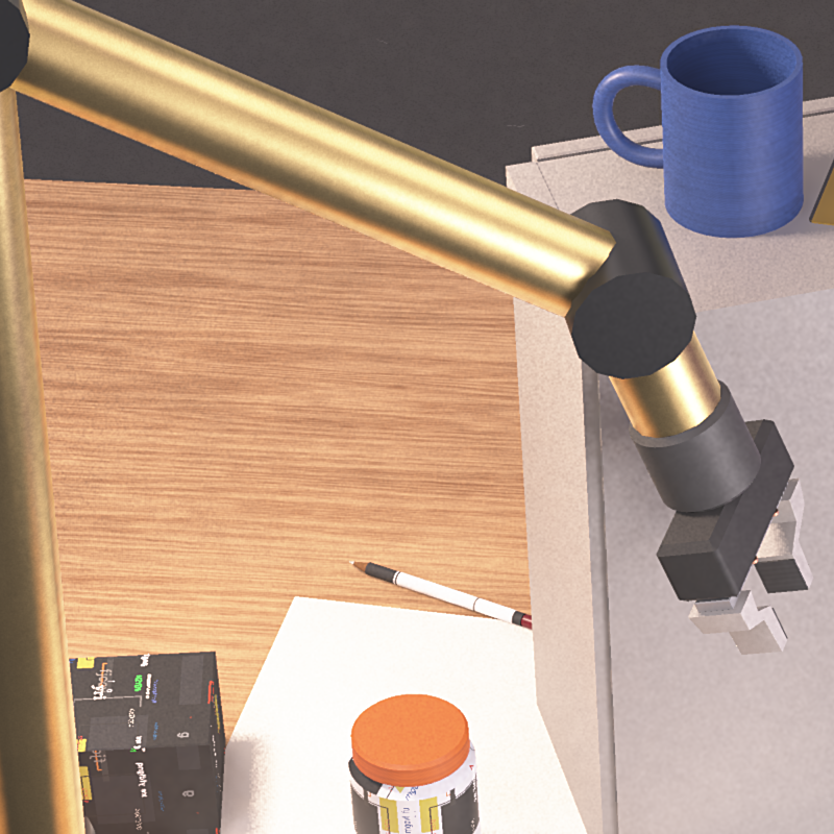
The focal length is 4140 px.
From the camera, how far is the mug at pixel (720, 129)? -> roughly 2.01 m
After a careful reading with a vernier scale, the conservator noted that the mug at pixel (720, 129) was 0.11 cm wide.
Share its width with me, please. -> It looks closer to 0.11 m, so I'd double-check that 0.11 cm.
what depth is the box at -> roughly 2.19 m
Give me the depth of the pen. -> roughly 2.38 m
